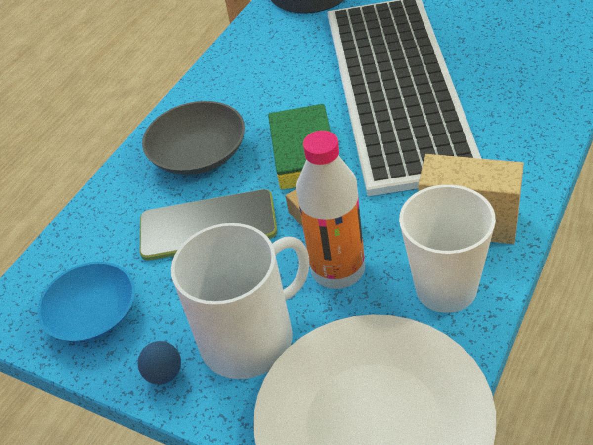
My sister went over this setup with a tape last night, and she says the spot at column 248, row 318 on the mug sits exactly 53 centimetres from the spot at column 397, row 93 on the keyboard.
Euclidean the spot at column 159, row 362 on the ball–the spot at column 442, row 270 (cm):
34.5
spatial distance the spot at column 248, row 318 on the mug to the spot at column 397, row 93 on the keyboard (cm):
53
